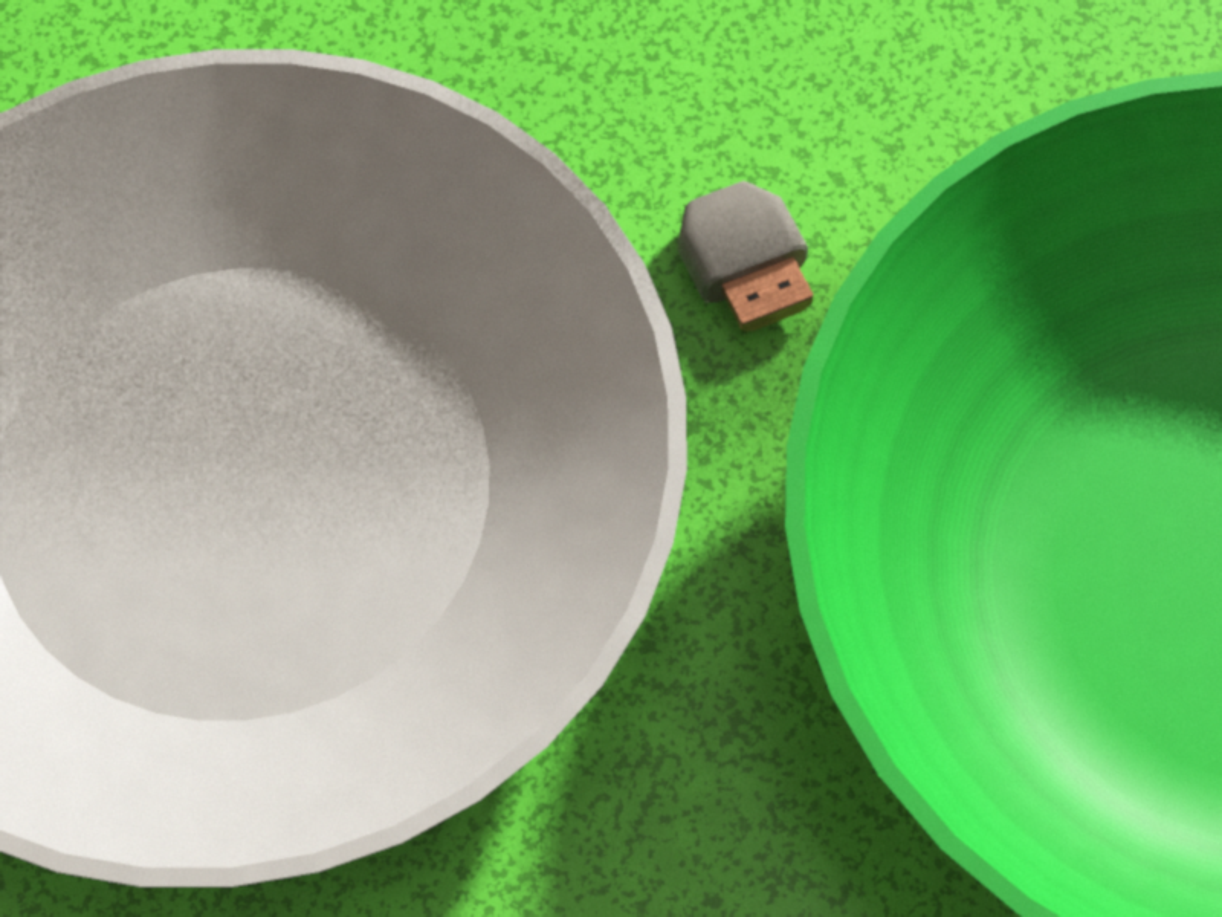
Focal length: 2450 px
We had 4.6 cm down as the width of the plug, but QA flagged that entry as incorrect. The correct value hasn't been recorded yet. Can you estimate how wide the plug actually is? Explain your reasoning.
Depth ≈ 43.9 cm
Edges: (693, 282), (797, 230)
Apparent size = sqrt((797 - 693)^2 + (282 - 230)^2) = 116 px
True size = depth * apparent size / focal length = 43.9 * 116 / 2450 = 2.1 cm
